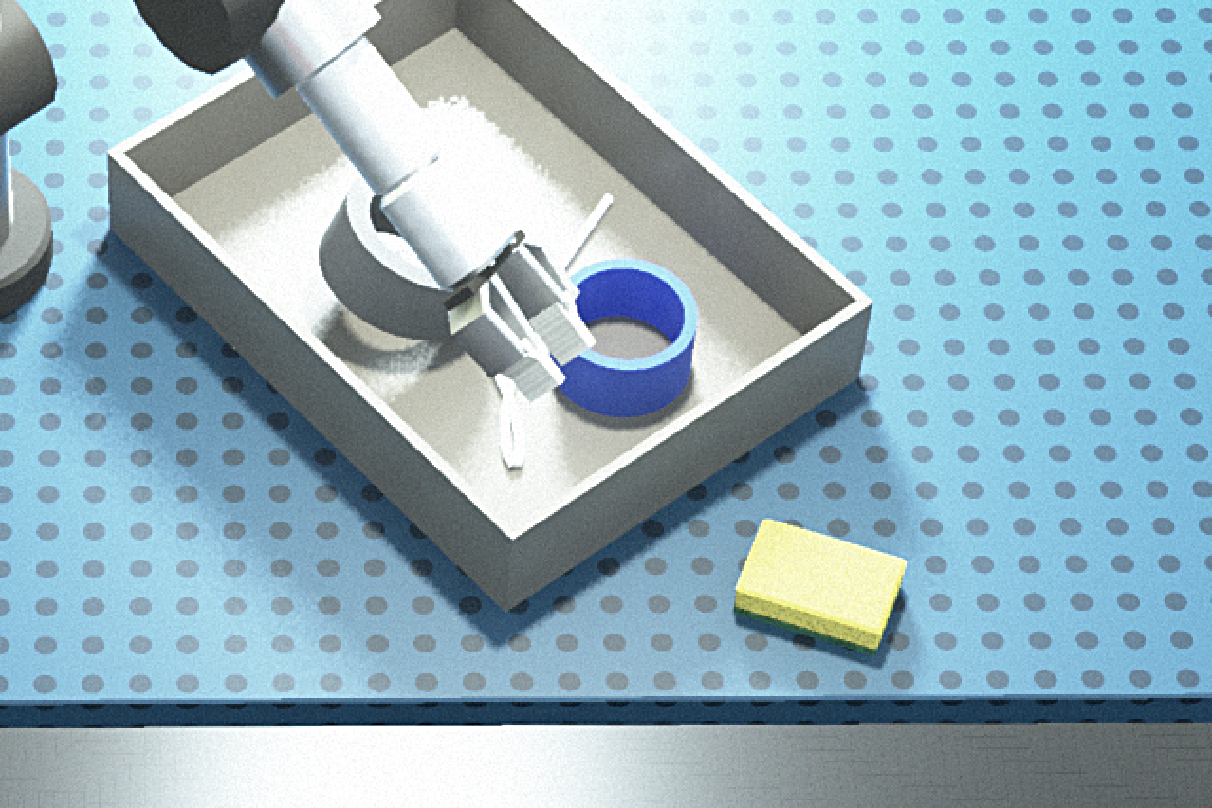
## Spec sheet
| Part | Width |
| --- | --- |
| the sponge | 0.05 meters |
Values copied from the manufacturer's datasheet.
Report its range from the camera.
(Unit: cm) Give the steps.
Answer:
Physical size = 5.0 cm (given)
Edges: (804, 634), (833, 540)
Size in the image = √((833 − 804)² + (634 − 540)²) = 98 px
Focal length ≈ 4500 px
Depth = focal length × physical size / size in the image = 4500 × 5.0 / 98 = 229.6 cm
